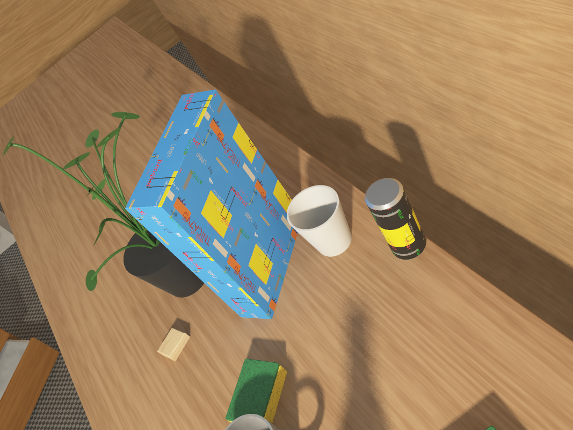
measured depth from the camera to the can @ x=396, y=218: 74.5cm
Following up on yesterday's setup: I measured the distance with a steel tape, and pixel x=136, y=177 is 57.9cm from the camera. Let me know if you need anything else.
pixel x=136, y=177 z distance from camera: 57.9cm
